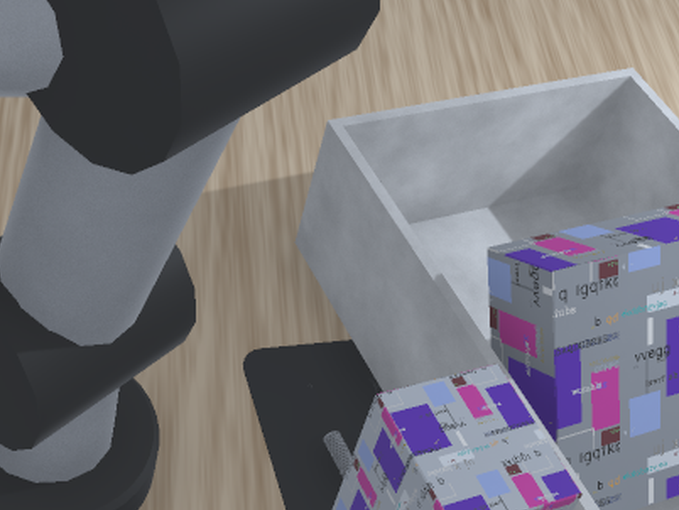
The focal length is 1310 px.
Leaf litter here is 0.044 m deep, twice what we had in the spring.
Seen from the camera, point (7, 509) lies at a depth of 0.73 m.
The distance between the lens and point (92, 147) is 0.499 m.
